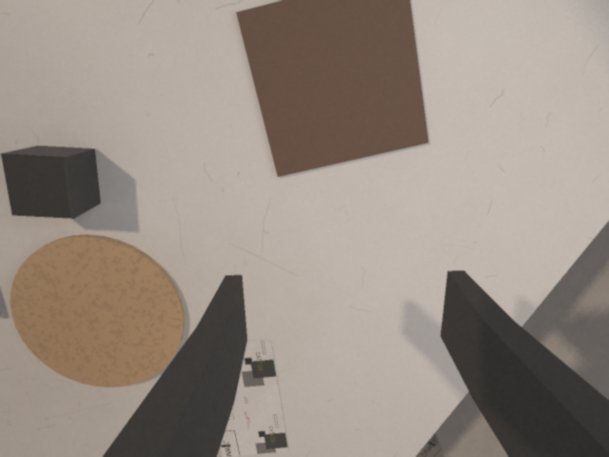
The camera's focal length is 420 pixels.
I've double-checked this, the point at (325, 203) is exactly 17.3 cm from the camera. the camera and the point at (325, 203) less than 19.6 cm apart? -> Yes.
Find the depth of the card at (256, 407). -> ~20.6 cm.
